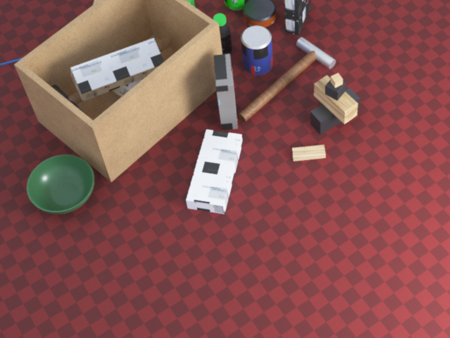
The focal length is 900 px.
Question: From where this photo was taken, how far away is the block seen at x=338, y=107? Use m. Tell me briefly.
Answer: That's 2.06 m.

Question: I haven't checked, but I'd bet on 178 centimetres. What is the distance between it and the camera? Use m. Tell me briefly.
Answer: 2.06 m, roughly.

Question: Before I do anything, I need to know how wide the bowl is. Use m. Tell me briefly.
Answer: Just about 0.15 m.

